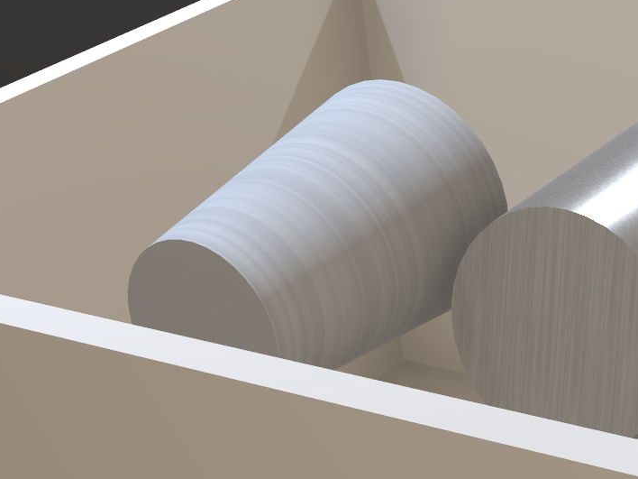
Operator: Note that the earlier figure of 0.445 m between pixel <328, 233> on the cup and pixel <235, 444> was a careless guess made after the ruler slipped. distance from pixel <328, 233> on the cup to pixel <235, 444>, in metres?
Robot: 0.082 m
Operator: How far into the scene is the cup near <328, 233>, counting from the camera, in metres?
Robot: 0.436 m
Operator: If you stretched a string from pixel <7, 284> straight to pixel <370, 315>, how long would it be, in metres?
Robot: 0.155 m
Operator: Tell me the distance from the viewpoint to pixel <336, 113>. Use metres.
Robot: 0.471 m
